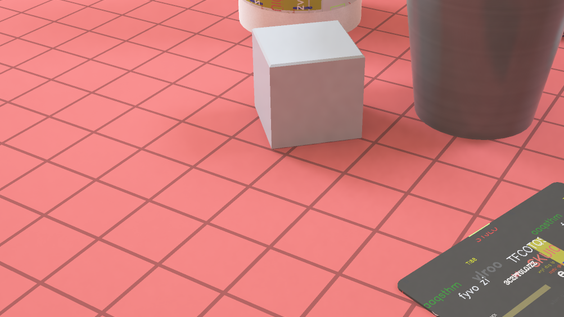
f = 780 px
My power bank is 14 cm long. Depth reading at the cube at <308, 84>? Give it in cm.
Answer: ~29.3 centimetres
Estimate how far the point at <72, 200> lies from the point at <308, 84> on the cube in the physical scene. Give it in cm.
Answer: ~9.6 centimetres
